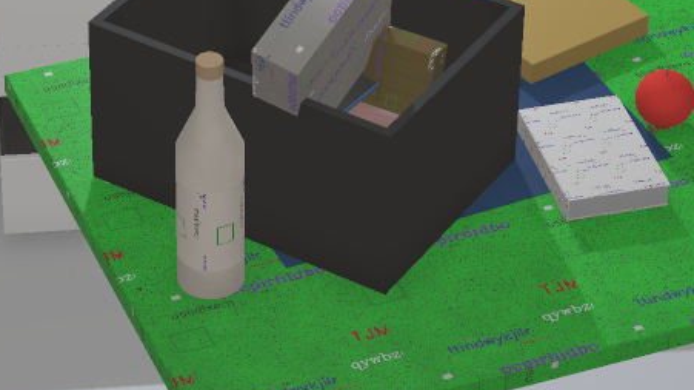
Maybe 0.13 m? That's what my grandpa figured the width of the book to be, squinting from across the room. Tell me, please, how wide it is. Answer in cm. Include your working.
Depth ≈ 368.9 cm
Edges: (537, 166), (648, 148)
Span in the image = √((648 − 537)² + (166 − 148)²) = 112 px
Focal length ≈ 3150 px
Real span = depth × span in the image ÷ focal length = 368.9 × 112 ÷ 3150 = 13.1 cm
